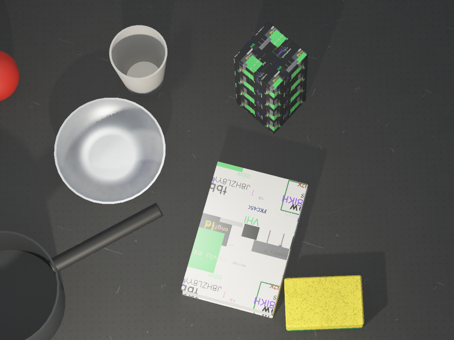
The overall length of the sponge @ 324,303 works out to 0.4 ft.
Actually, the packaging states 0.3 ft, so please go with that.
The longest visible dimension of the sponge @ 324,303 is 0.3 ft.
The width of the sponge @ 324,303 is 0.2 ft.
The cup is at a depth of 7.1 ft.
